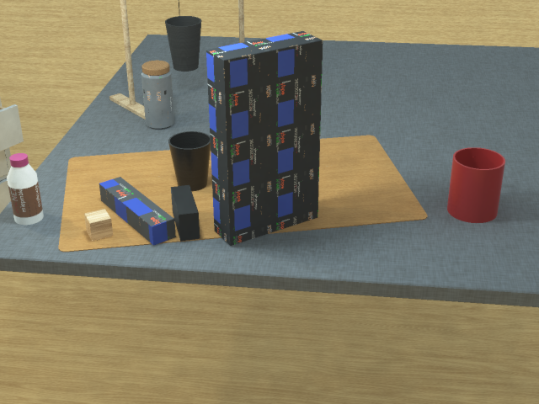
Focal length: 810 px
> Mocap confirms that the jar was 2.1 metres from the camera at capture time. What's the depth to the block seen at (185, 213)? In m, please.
Approx. 1.64 metres.
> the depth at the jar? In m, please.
2.1 metres.
